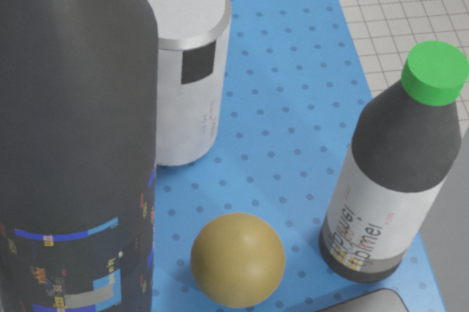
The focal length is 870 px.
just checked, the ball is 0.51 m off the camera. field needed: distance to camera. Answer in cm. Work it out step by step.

Distance: about 51.0 cm, as given
There's nothing to calculate: the depth is 51.0 cm.
